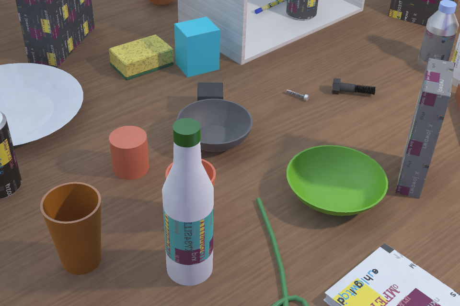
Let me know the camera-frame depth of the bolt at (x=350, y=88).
112.1 centimetres
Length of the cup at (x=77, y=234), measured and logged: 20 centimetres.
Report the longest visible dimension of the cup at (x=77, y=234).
20 centimetres
